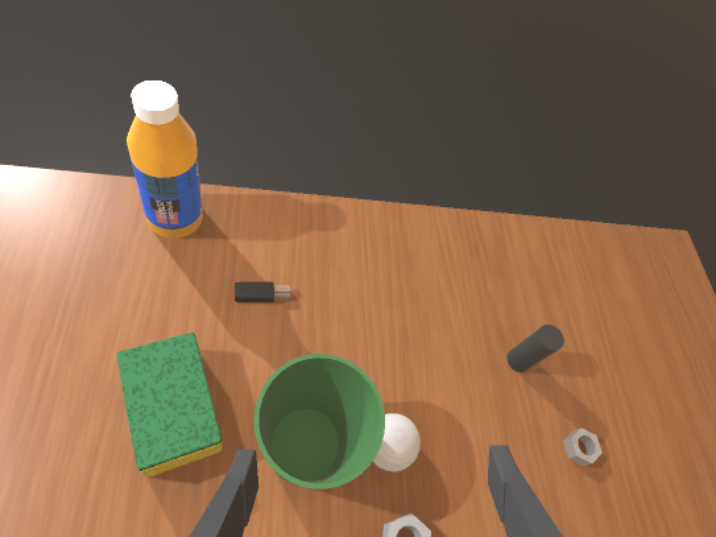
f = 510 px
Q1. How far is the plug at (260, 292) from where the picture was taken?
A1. Approximately 451 millimetres.

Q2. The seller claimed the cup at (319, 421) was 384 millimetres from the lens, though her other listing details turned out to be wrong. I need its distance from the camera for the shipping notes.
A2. I'd estimate 416 millimetres.

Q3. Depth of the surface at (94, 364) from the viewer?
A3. Around 406 millimetres.

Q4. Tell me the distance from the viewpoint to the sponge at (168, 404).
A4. The camera is 366 millimetres from the sponge at (168, 404).

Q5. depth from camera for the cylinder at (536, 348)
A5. Somewhere near 438 millimetres.

